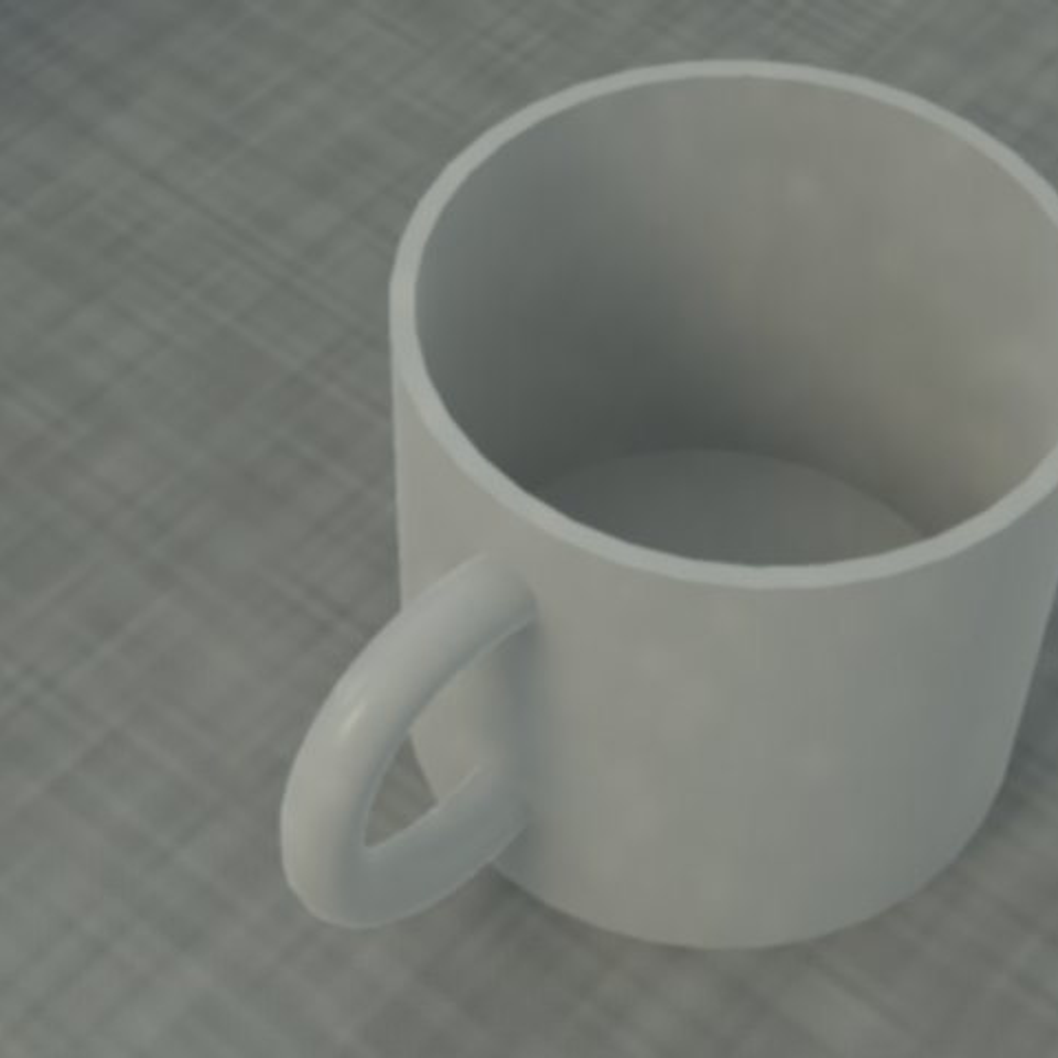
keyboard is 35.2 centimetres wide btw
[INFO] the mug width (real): 8.3 centimetres
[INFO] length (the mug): 11.8 centimetres
